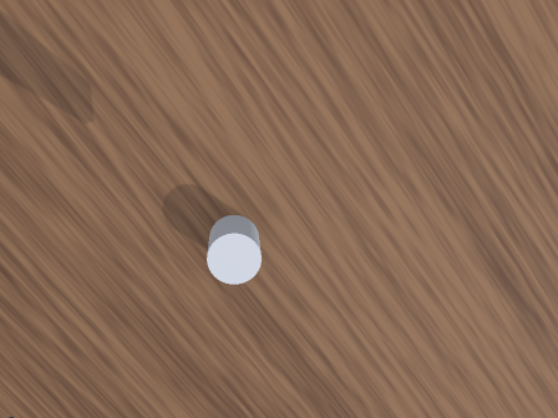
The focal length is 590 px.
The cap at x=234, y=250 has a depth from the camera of 196 mm.
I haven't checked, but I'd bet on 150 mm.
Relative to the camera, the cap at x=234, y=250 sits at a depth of 196 mm.
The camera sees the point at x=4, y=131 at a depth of 201 mm.
